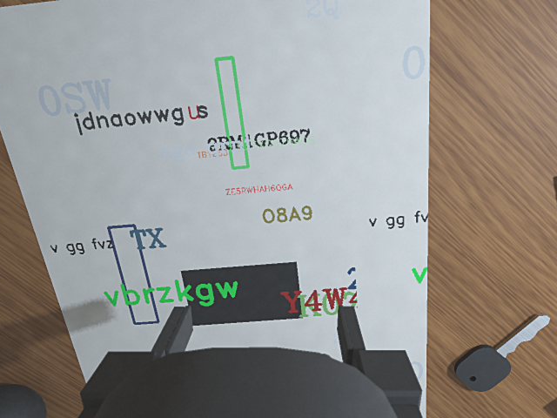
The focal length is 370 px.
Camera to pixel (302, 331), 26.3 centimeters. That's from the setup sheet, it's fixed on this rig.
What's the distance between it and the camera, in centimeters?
26.3 centimeters
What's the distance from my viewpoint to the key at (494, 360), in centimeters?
25.5 centimeters
